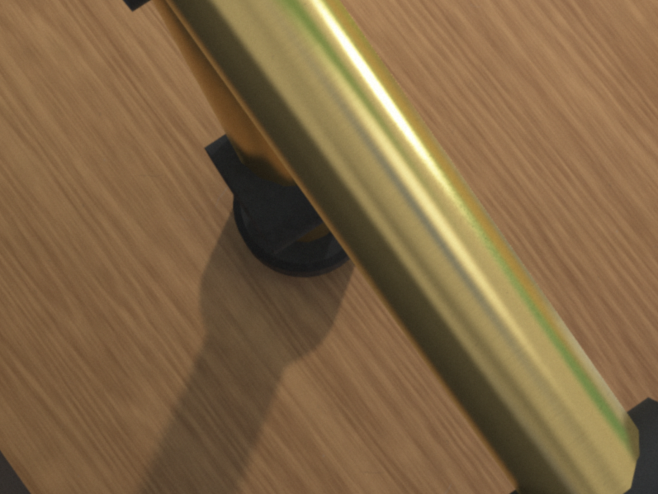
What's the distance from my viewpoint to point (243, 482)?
63.4 cm
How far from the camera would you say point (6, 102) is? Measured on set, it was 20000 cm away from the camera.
It looks closer to 65.7 cm, so I'd double-check that 20000 cm.
